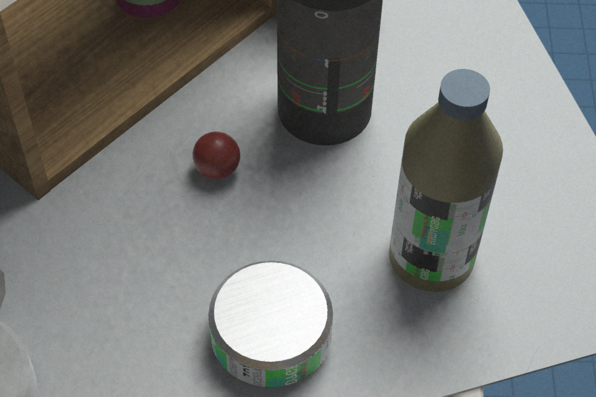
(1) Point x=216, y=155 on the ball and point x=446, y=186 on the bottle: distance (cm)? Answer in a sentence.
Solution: It's about 20.6cm.
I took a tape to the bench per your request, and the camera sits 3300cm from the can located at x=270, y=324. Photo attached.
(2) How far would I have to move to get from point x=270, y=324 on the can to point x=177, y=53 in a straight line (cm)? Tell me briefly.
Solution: Straight line: 27.7cm.
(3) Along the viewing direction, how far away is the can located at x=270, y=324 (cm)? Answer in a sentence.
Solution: About 77.7cm, going by the photo. Is 3300cm a typo?
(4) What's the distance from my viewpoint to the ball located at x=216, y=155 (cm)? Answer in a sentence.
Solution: I'd say 86.1cm.
